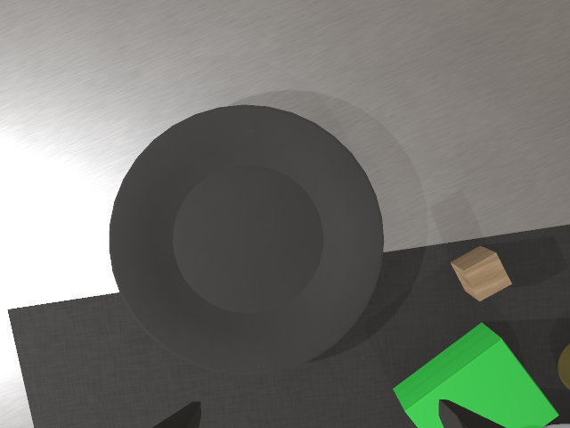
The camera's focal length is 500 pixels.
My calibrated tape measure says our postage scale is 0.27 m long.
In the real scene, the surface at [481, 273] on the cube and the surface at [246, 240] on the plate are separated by 0.202 m, point to point.
